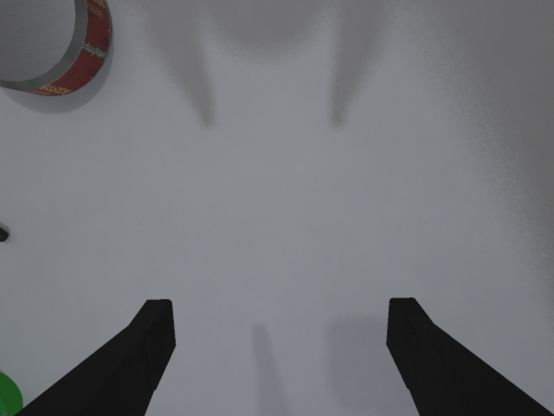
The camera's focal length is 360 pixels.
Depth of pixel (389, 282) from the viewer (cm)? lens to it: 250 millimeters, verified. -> 25 cm
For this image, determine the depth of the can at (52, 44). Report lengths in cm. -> 19.9 cm
